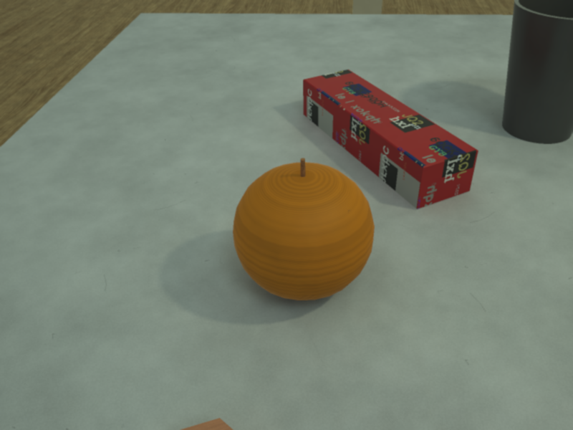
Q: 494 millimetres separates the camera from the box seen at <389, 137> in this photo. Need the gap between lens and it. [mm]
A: 494
